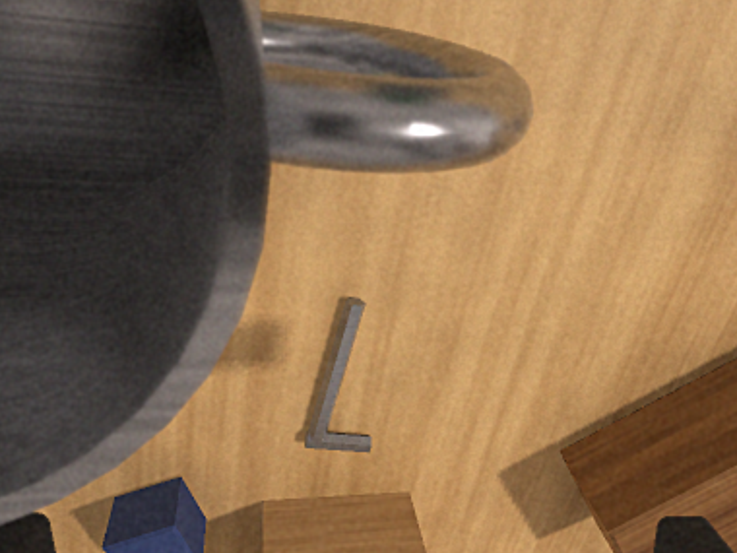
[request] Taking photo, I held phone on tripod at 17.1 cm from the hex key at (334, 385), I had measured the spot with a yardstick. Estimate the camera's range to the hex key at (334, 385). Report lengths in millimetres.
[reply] 171 millimeters
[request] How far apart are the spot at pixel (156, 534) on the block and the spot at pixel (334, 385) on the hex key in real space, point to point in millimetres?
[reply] approximately 61 millimeters
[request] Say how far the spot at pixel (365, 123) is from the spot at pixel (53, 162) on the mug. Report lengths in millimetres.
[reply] approximately 98 millimeters
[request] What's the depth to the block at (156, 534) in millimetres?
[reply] approximately 167 millimeters
